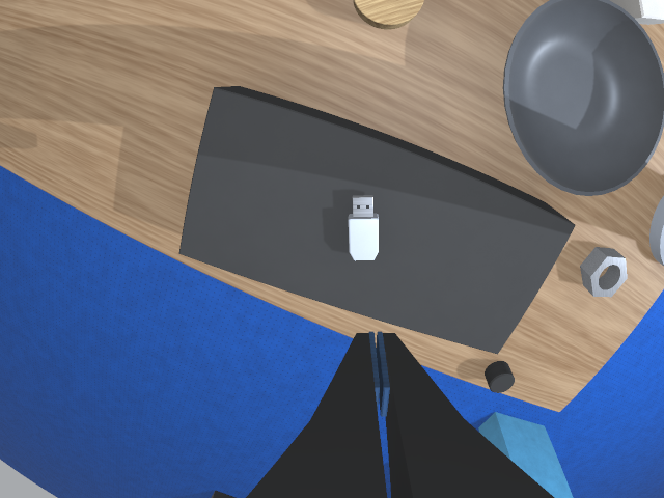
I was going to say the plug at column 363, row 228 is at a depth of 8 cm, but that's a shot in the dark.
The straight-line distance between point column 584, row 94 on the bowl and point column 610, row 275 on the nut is 16 cm.
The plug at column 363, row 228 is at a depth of 22 cm.
